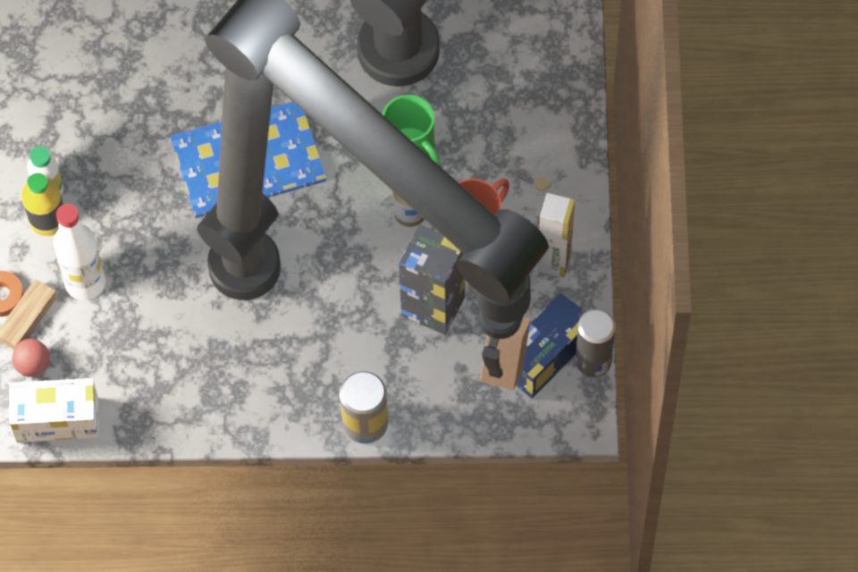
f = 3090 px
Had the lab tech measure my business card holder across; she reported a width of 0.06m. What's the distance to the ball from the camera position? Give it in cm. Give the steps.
Real size ~ 5.6 cm
Endpoints: (17, 371), (44, 344)
Size in pixels = sqrt((44 - 17)**2 + (371 - 344)**2) = 38 px
Depth = focal length * real size / size in pixels = 3090 * 5.6 / 38 = 455.4 cm
